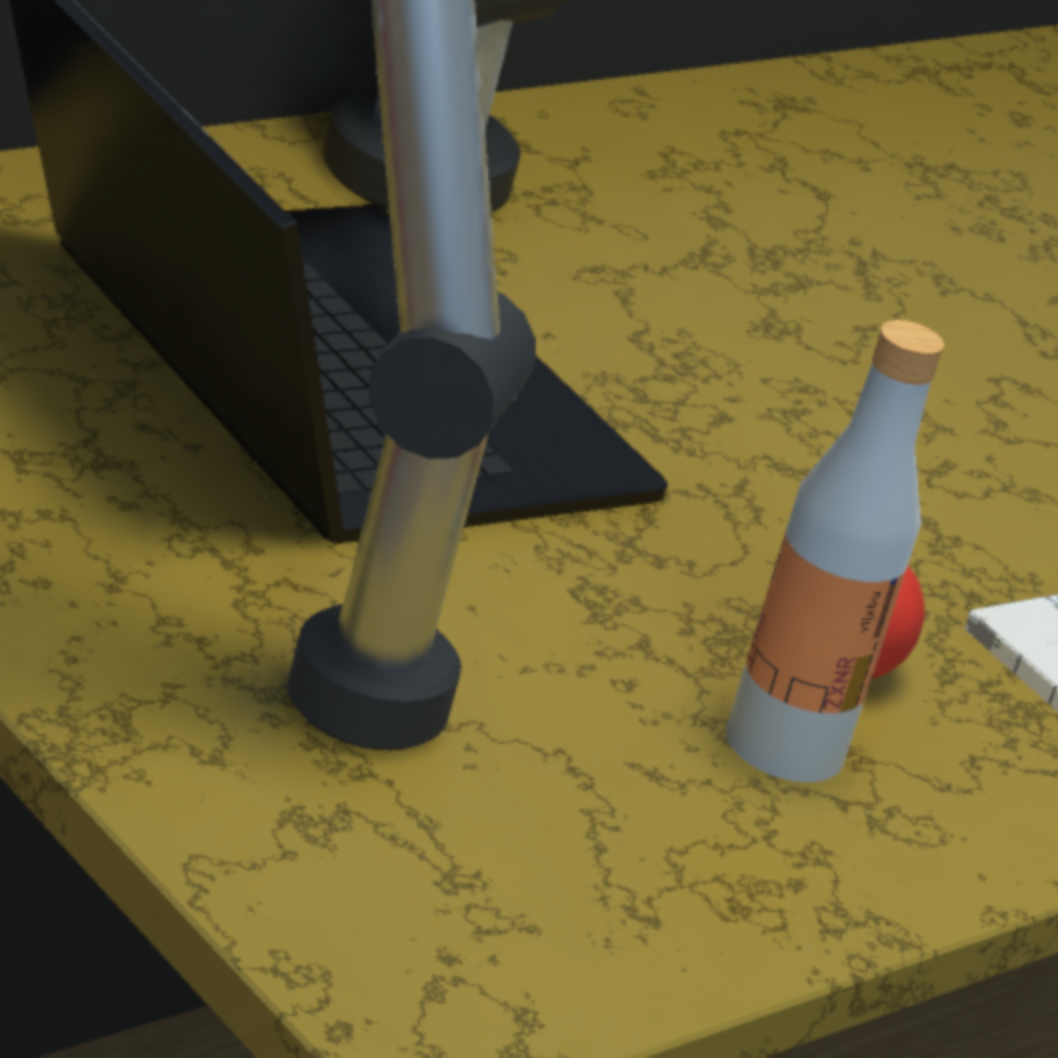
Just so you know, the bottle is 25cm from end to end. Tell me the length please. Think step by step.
Physical size = 25.0 cm (your figure)
Answer: 25.0 cm
